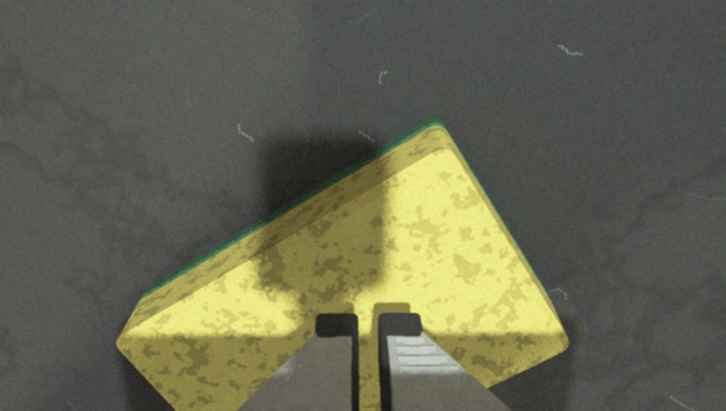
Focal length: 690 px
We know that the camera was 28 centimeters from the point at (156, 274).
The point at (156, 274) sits 28 centimeters from the camera.
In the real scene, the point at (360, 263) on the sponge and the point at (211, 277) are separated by 5.5 centimeters, point to point.
